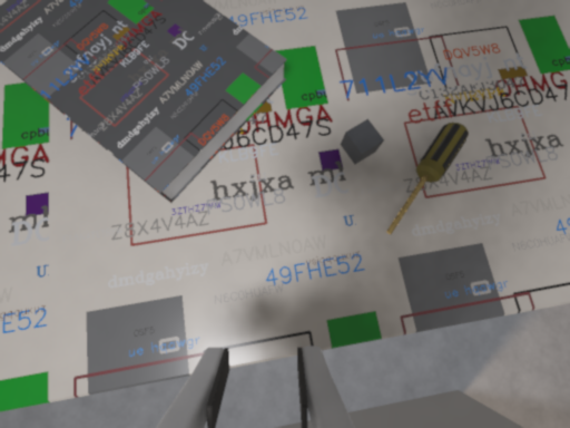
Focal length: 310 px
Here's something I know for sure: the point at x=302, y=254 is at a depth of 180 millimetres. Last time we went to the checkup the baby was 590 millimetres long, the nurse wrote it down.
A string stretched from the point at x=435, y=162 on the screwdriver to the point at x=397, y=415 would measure 647 millimetres.
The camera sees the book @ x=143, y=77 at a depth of 182 millimetres.
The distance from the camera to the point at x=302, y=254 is 180 millimetres.
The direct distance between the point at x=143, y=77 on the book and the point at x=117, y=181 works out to 64 millimetres.
